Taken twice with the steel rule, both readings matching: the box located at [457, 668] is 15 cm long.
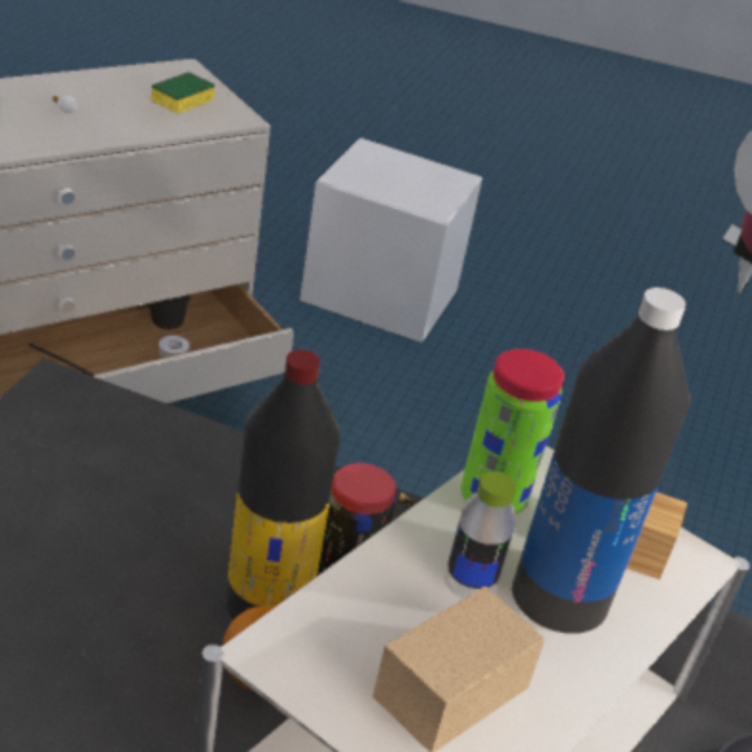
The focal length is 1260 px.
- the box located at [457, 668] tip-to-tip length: 15 cm.
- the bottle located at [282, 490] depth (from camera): 137.8 cm.
